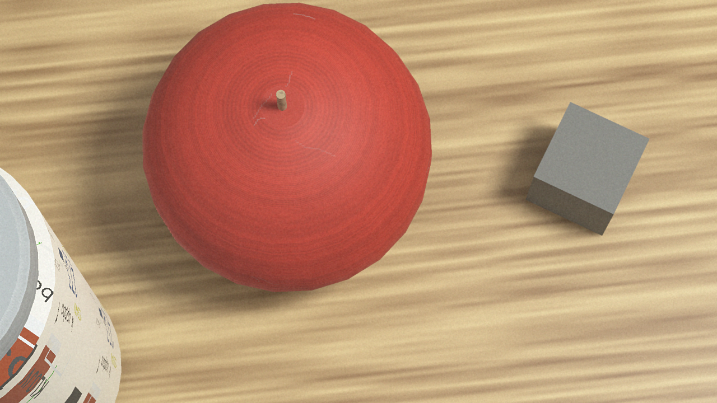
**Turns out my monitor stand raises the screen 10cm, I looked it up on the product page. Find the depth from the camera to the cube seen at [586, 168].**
It's 54cm away.

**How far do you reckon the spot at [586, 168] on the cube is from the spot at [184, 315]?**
Close to 13cm.

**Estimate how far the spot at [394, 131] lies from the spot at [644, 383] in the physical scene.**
They're about 12cm apart.

